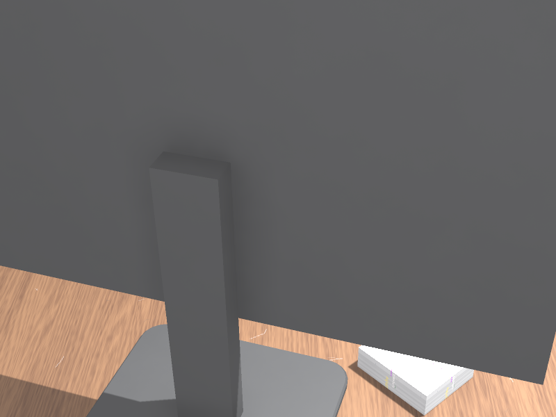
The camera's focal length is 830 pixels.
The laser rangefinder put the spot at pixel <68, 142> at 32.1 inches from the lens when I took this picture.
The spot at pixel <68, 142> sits 32.1 inches from the camera.
